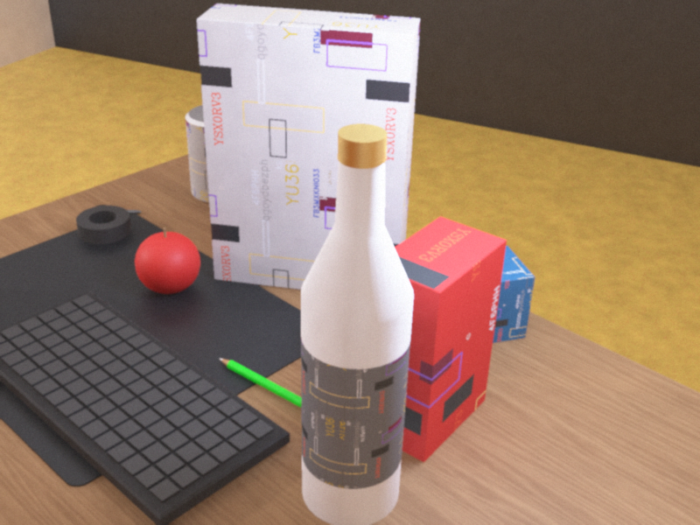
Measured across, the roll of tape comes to 5.9 cm.
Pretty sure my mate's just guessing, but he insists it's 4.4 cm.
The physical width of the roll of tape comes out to 5.9 cm.
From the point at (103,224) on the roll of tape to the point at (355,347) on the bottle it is 53.1 cm.
